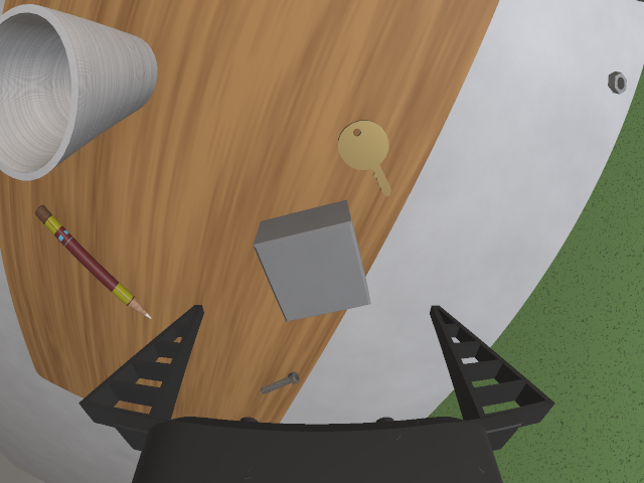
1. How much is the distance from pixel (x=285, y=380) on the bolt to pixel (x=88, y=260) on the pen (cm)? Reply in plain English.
That's roughly 17.4 cm.
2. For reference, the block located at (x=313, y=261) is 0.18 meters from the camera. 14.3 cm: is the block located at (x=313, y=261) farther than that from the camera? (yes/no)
Yes
